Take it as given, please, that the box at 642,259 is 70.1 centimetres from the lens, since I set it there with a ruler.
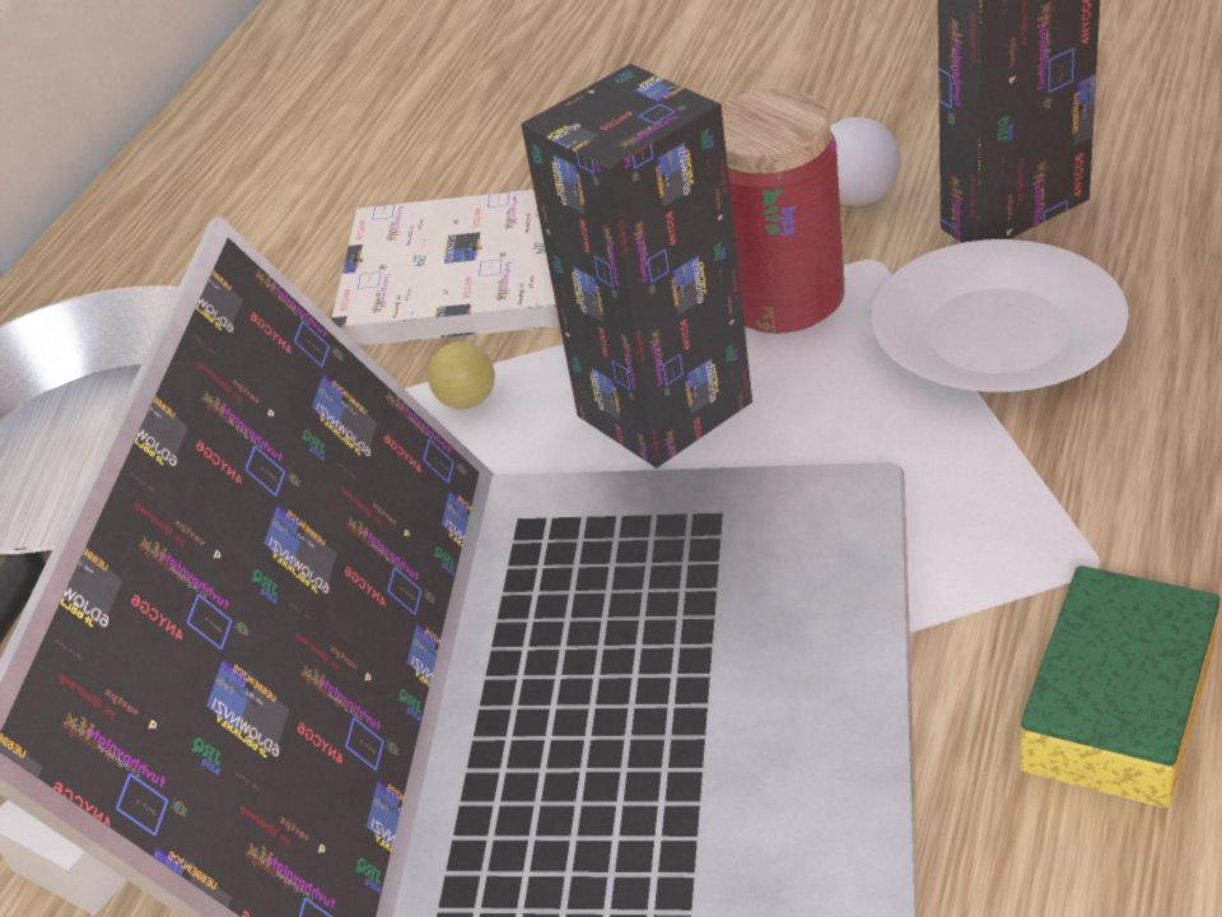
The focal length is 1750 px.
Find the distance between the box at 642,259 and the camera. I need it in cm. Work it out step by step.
Distance = 70.1 cm (your figure)
Answer: 70.1 cm
